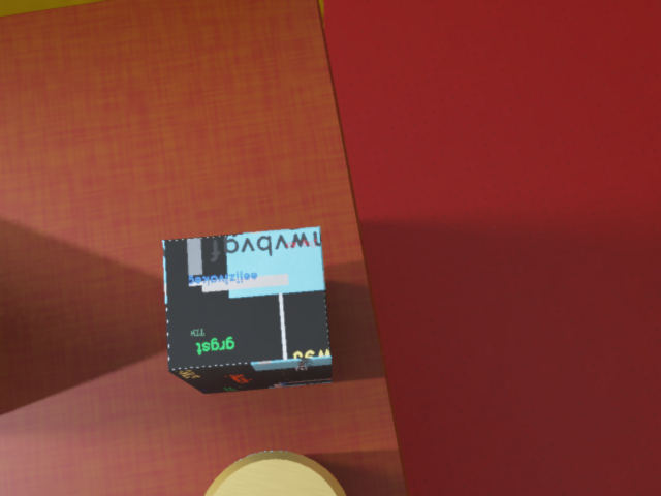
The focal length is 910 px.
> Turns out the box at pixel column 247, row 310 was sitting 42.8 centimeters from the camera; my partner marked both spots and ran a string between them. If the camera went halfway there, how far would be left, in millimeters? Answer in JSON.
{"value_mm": 214}
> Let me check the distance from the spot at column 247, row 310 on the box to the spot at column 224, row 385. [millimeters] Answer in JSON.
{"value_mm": 92}
